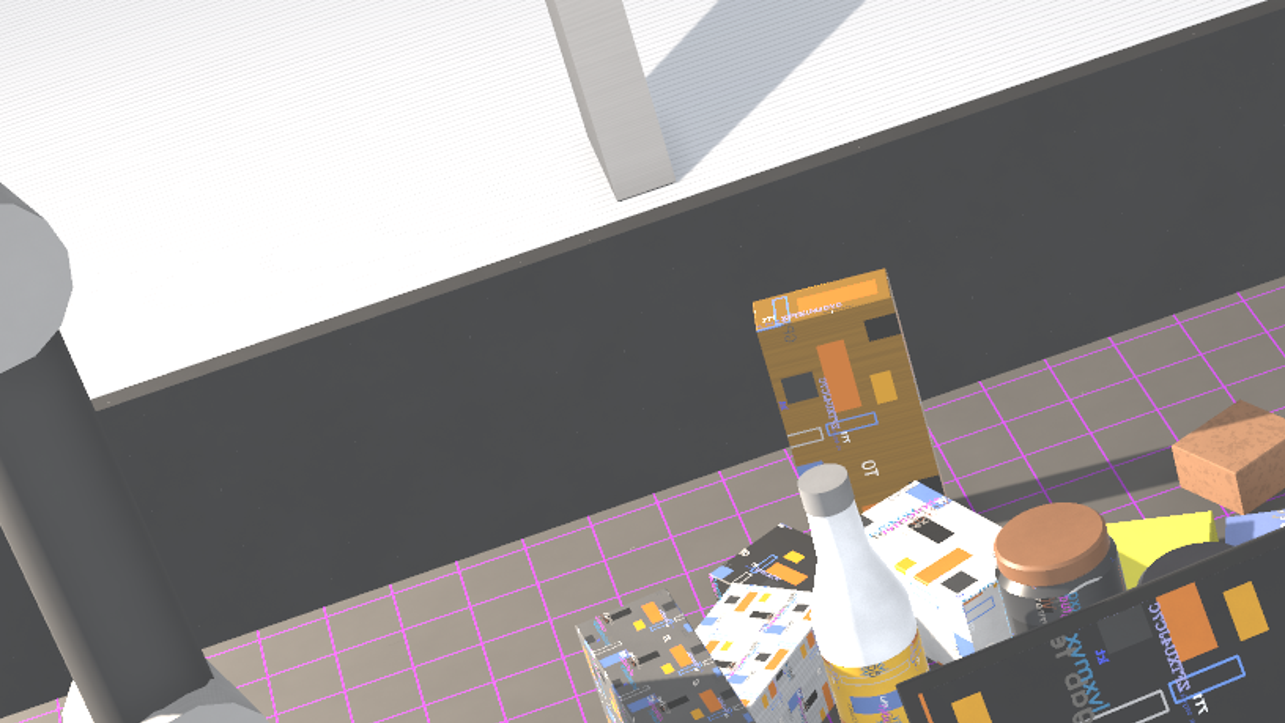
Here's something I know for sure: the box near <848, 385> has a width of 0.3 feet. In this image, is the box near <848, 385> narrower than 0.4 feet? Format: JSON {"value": true}
